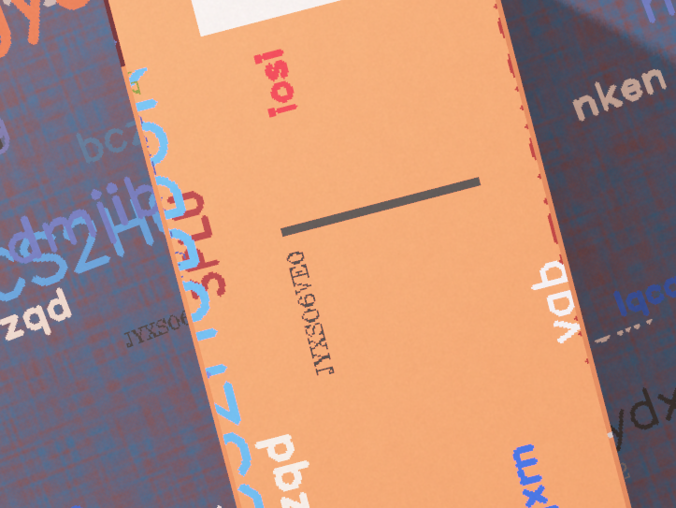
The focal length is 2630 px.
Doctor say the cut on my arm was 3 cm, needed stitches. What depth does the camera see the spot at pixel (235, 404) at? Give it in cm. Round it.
40 cm.
